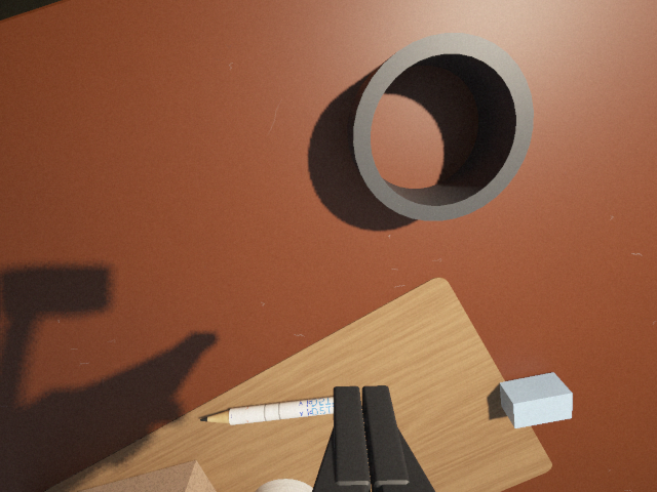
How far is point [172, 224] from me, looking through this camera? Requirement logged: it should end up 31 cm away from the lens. 25 cm
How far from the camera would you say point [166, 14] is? 21 cm
